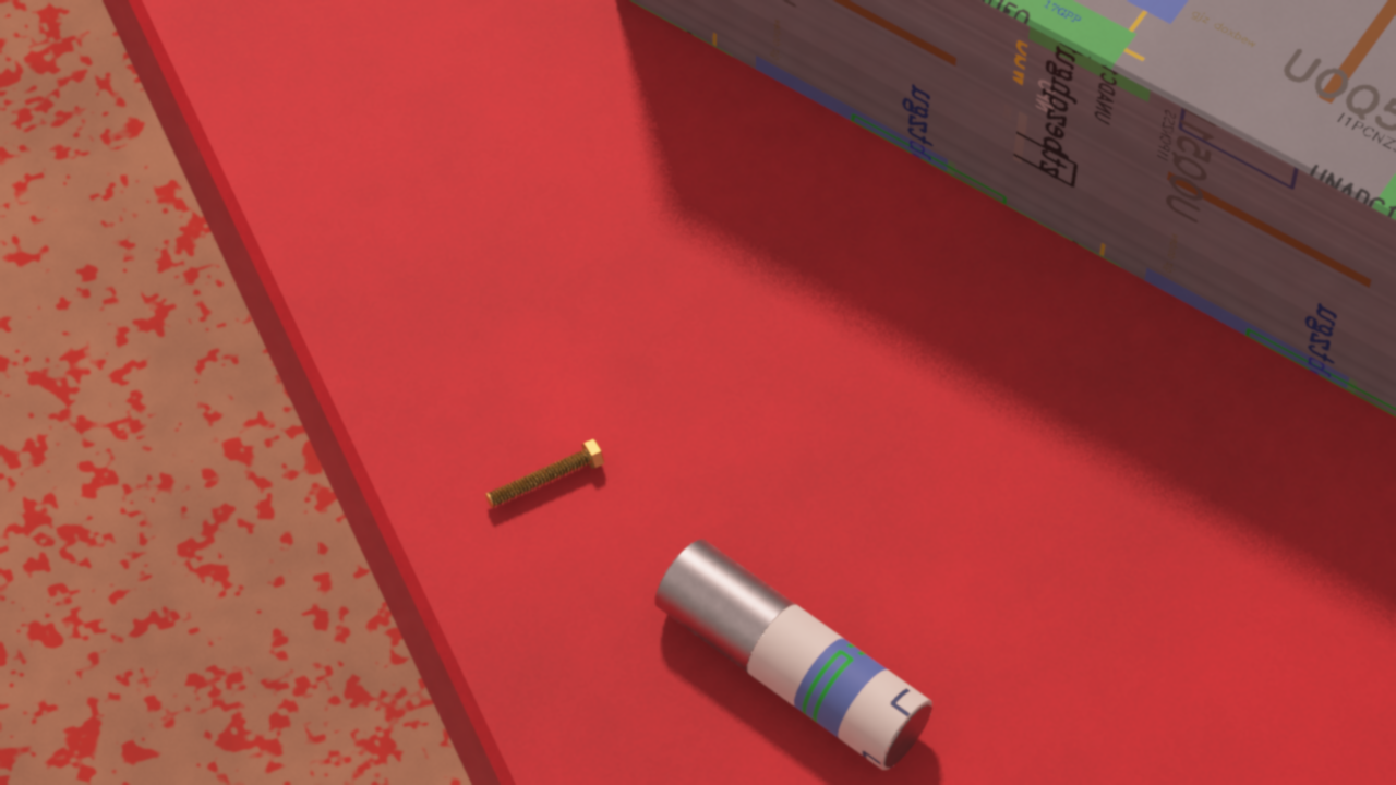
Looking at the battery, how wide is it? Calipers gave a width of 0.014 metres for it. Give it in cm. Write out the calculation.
True span = 1.4 cm (as stated)
No estimate is needed, so the answer is 1.4 cm.
